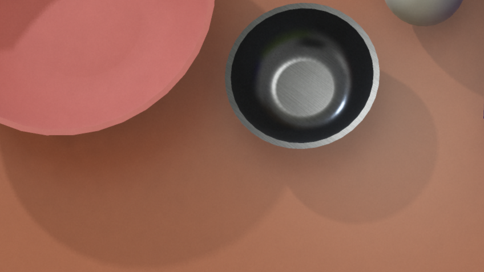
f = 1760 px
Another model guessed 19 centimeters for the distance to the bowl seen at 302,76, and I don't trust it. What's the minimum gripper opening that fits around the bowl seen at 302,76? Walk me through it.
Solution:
Depth ≈ 88.2 cm
Opposite edges: (248, 129), (355, 22)
Size in the image = √((355 − 248)² + (129 − 22)²) = 151 px
True size = depth × size in the image / focal length = 88.2 × 151 / 1760 = 7.6 cm
